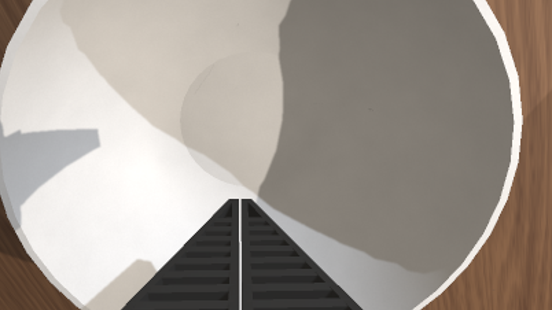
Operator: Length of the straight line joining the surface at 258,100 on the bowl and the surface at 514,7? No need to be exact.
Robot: About 14 cm.
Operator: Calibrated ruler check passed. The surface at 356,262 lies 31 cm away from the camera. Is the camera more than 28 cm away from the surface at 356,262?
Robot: Yep.
